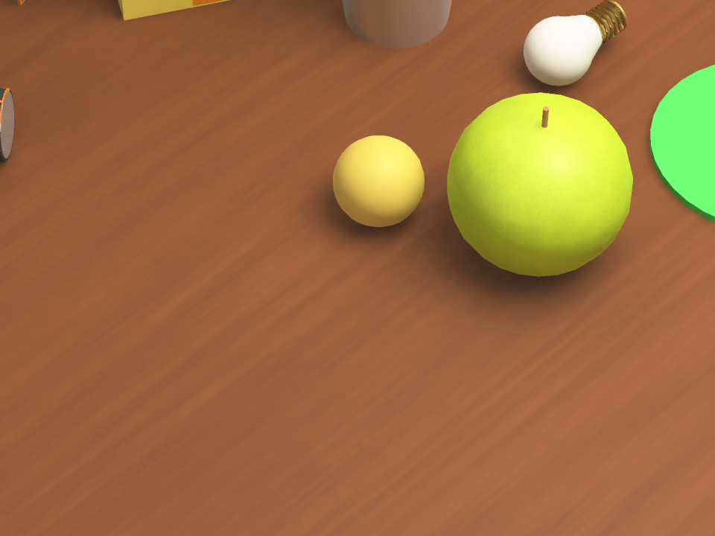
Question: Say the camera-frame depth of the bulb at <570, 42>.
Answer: Around 1.068 m

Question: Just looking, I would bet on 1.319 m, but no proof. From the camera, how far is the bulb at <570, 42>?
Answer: Around 1.068 m

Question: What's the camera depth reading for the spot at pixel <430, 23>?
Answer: Around 1.099 m

